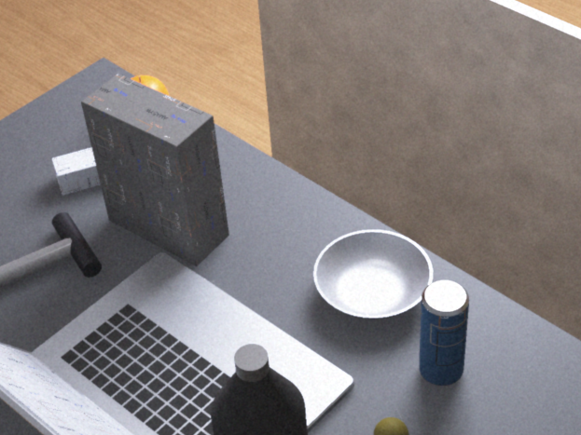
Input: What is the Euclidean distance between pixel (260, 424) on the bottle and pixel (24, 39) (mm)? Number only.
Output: 2359
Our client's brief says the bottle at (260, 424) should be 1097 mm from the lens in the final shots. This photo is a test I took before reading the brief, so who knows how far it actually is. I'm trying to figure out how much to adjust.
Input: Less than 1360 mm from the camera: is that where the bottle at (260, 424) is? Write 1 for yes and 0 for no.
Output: 1
